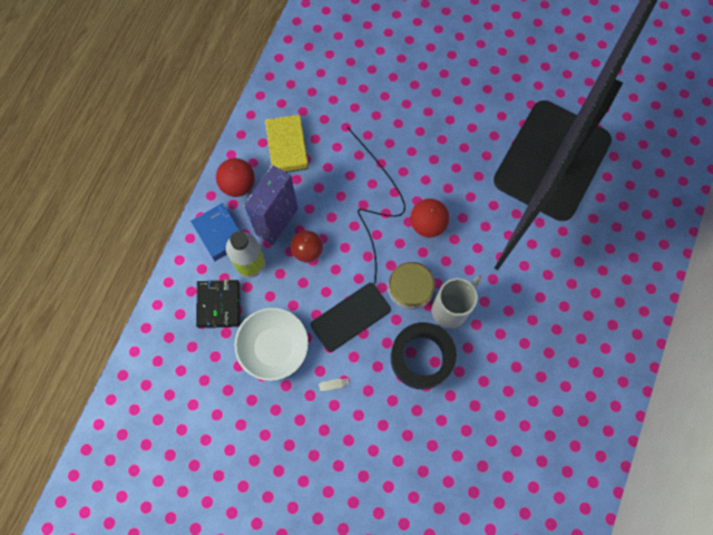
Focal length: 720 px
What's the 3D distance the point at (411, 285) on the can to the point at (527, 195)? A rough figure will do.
0.3 m

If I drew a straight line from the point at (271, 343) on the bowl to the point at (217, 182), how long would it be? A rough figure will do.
0.3 m

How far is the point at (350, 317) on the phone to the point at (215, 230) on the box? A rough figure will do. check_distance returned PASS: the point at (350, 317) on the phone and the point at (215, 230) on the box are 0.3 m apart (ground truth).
0.3 m

